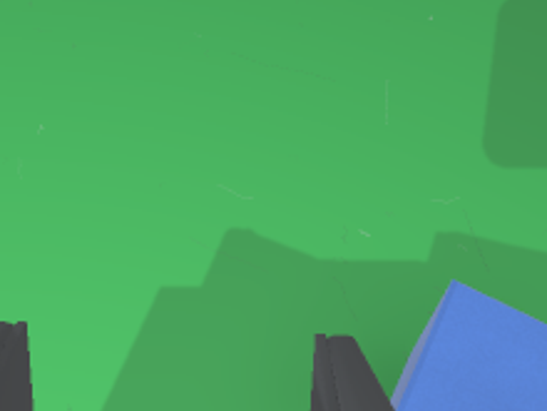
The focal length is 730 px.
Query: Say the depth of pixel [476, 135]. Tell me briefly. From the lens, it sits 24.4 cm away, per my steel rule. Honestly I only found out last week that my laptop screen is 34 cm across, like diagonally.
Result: 24.4 cm, as you mentioned.
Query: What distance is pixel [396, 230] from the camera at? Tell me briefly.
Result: It's 21.6 cm away.
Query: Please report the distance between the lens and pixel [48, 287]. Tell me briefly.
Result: 18.9 cm from the camera.
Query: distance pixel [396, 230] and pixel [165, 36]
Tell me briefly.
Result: It comes to 10.8 cm.
